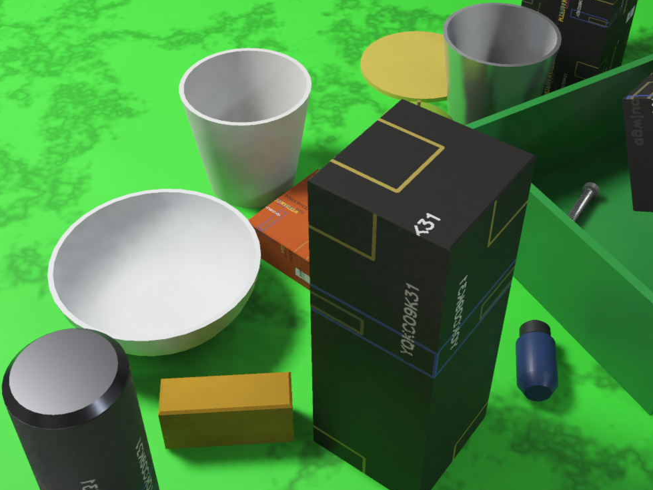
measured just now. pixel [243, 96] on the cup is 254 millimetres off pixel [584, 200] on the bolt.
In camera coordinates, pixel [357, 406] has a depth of 475 millimetres.
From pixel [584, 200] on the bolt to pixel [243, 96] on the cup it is 254 millimetres.
